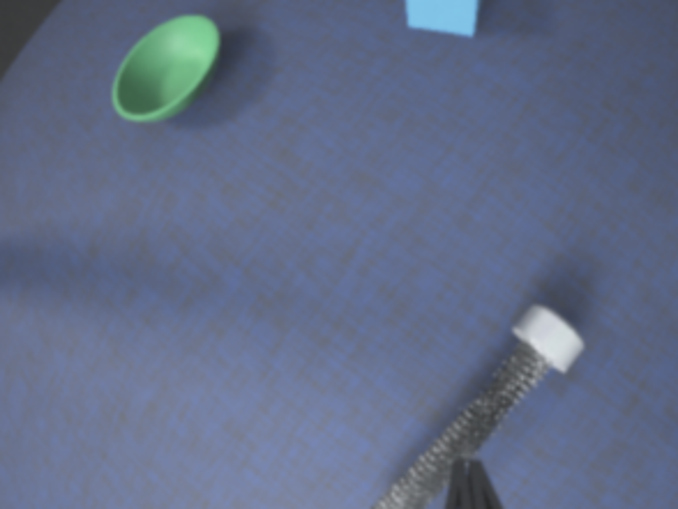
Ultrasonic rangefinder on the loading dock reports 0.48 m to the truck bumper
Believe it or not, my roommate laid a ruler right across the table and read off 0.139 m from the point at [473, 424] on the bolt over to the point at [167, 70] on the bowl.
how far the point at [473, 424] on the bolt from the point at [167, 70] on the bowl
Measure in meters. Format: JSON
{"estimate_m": 0.139}
